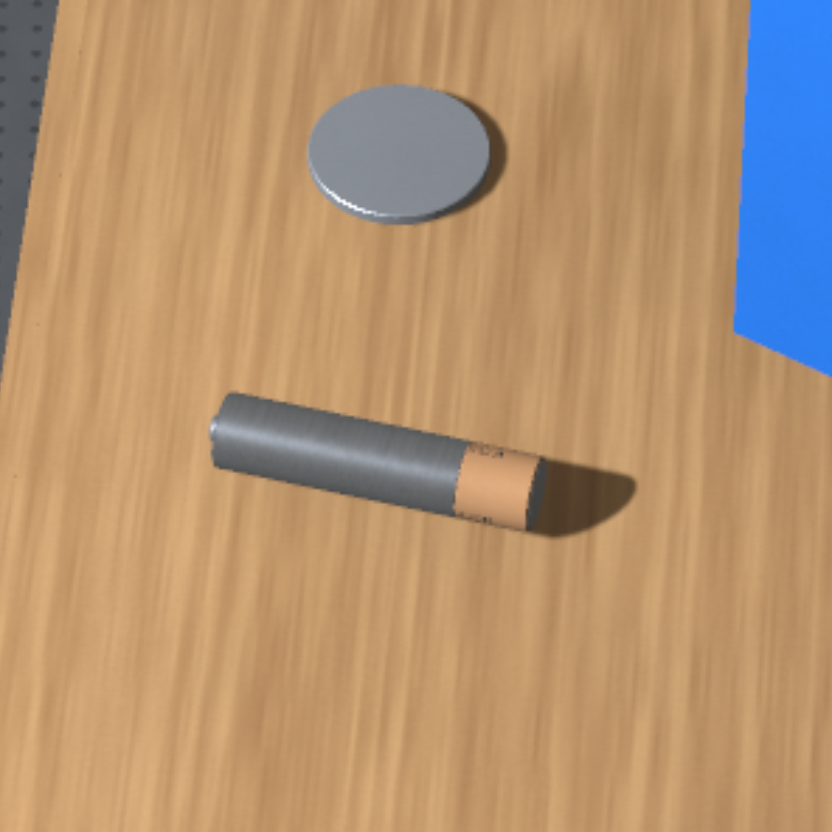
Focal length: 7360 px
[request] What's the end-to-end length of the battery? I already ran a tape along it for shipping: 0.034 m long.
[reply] It's 0.034 m long.
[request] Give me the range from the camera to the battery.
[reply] That's 0.738 m.
